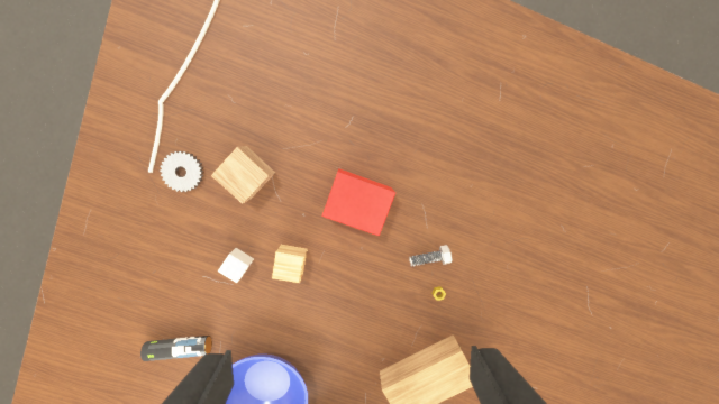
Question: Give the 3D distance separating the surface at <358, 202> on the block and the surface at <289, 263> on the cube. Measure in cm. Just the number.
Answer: 9.7

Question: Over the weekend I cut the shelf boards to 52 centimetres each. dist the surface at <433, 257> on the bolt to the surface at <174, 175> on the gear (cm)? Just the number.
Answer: 28.4

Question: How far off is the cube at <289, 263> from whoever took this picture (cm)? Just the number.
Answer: 35.9

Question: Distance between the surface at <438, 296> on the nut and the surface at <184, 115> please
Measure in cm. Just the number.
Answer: 33.6

